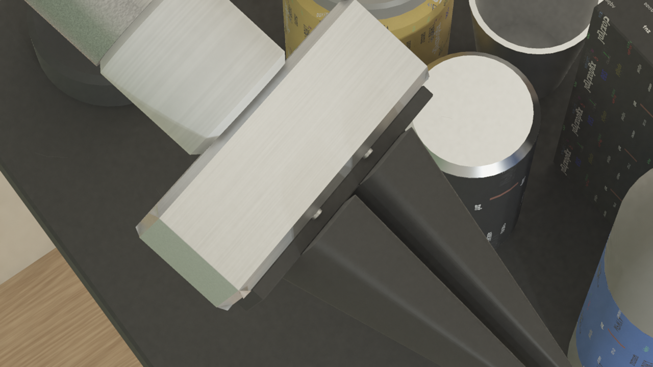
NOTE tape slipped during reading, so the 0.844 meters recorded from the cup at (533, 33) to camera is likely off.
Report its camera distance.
Approx. 1.044 meters
